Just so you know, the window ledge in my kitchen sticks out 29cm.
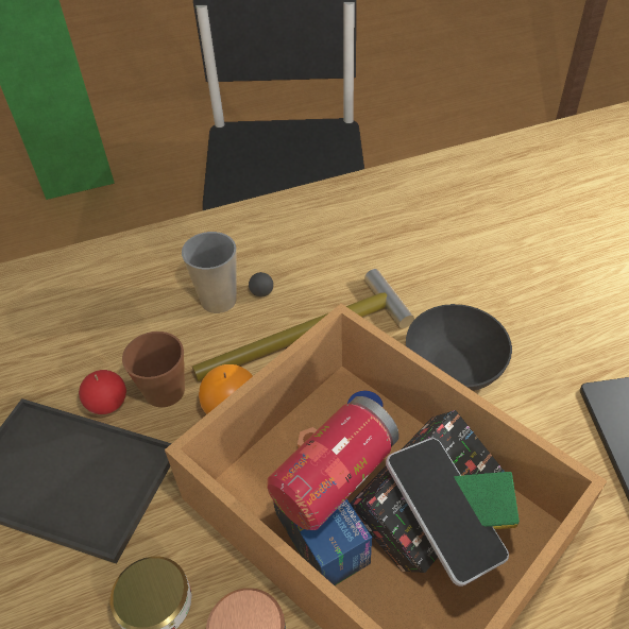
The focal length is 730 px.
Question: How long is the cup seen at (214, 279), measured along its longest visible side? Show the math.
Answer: Depth ≈ 110.0 cm
Opposite edges: (208, 232), (210, 311)
Size in pixels = √((210 - 208)² + (311 - 232)²) = 79 px
Physical size = depth · size in pixels / focal length = 110.0 · 79 / 730 = 11.9 cm
